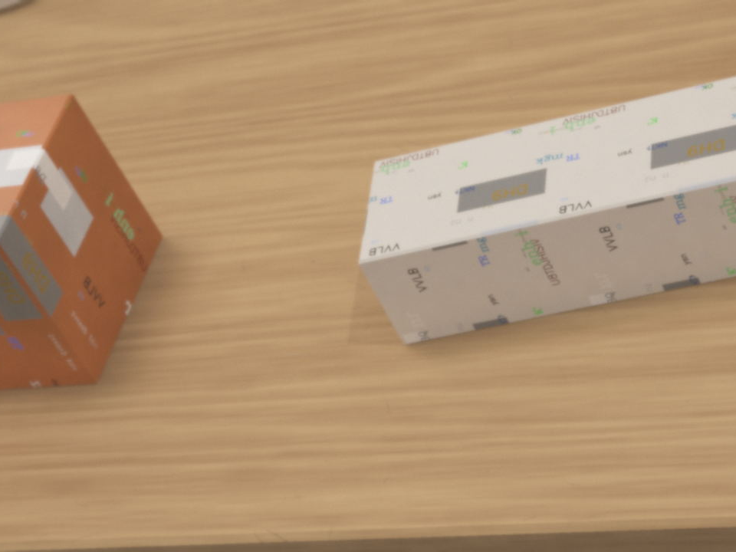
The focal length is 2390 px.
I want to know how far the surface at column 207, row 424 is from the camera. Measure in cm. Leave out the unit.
75.6
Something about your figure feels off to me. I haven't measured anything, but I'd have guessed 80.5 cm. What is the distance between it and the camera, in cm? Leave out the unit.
75.6
